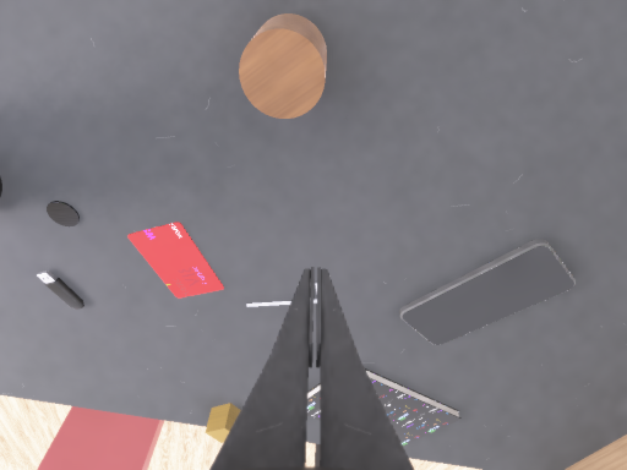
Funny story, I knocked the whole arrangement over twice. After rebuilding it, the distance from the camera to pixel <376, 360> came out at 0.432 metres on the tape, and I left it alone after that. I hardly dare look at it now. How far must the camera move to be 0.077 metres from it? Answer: It works out to 0.355 metres.
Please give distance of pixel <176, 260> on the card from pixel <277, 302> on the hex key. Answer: Going straight from pixel <176, 260> on the card to pixel <277, 302> on the hex key covers 0.103 metres.
